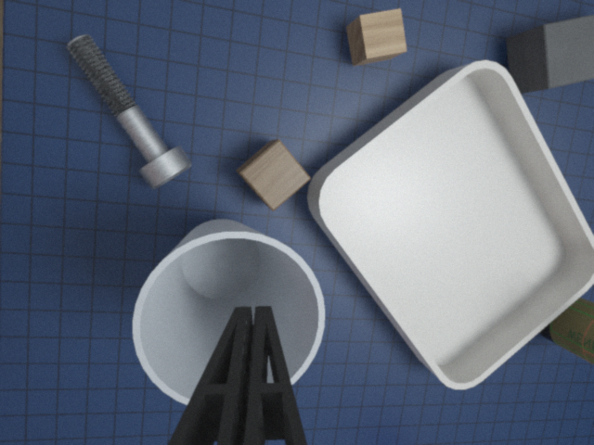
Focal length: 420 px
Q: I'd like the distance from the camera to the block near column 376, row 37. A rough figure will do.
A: about 0.27 m
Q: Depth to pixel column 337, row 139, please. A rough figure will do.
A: about 0.3 m
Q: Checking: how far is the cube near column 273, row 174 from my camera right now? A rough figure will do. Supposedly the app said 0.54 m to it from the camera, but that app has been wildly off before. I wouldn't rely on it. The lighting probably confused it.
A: about 0.26 m
